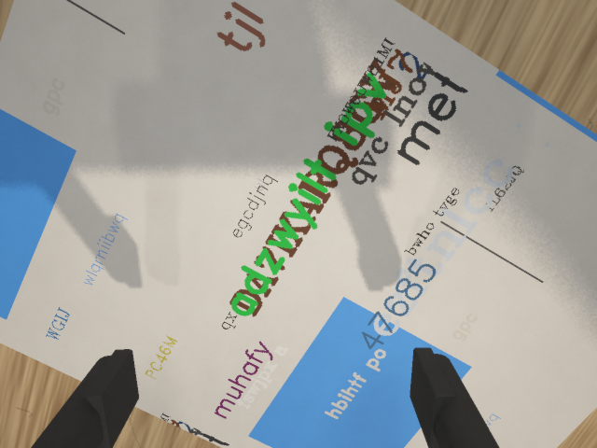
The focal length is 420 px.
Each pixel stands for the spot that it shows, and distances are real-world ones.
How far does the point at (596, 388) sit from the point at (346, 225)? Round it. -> 0.14 m
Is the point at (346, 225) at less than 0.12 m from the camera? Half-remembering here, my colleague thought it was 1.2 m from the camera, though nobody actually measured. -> nope
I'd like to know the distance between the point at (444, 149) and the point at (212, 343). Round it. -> 0.13 m
